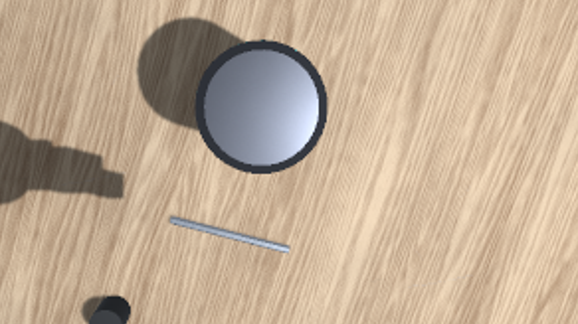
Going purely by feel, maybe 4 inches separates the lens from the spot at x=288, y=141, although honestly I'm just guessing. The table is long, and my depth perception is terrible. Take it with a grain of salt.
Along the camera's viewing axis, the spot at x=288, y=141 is 11 inches out.
